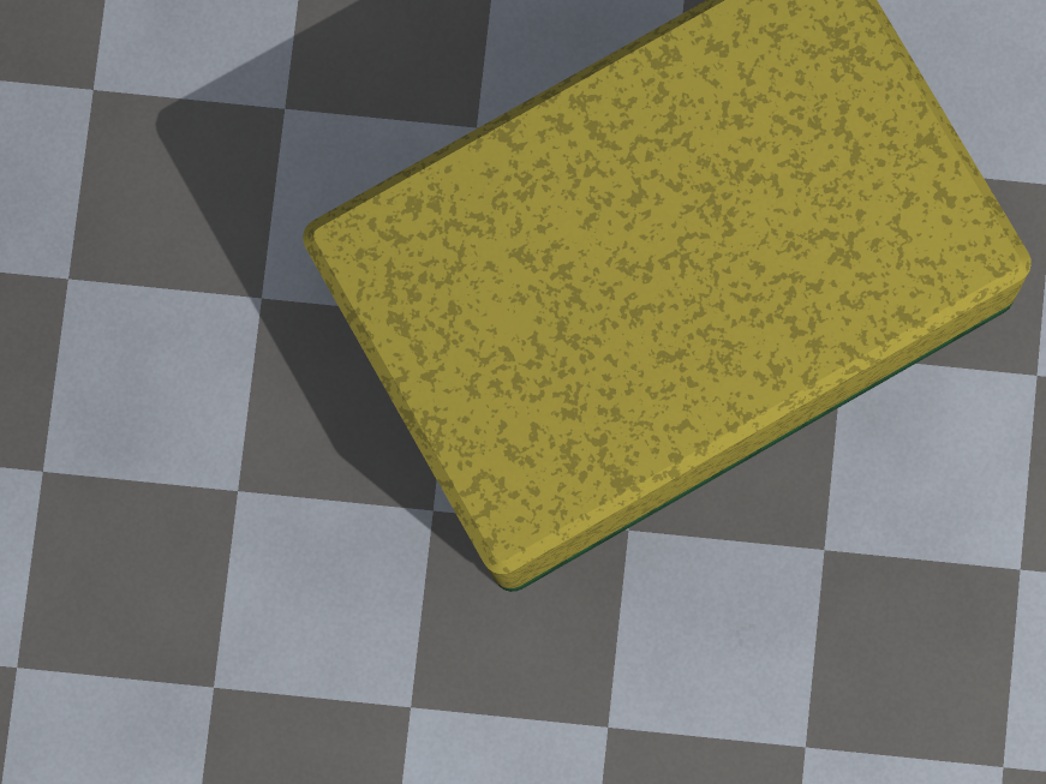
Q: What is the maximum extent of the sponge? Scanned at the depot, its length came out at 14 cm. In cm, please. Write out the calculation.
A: Real size ≈ 14.0 cm (from the question)
No estimate is needed, so the answer is 14.0 cm.
